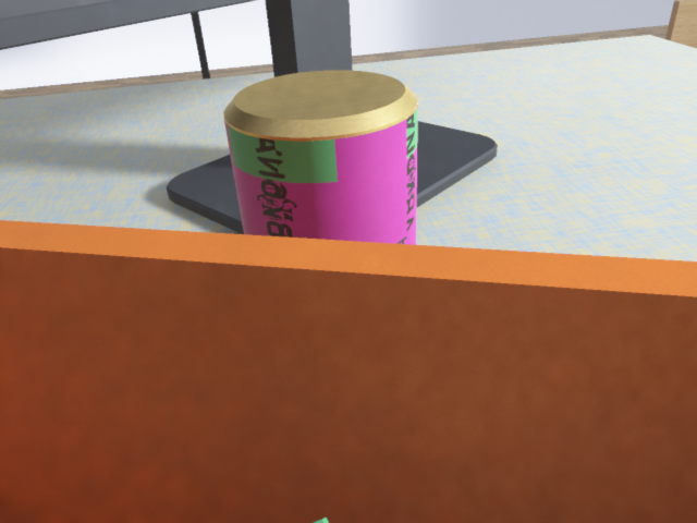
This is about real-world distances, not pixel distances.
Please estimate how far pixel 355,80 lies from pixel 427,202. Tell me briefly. Estimated: 0.194 m.
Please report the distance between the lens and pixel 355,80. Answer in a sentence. I'd estimate 0.201 m.
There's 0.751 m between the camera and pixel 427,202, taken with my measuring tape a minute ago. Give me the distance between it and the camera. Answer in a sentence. The depth is 0.751 m.
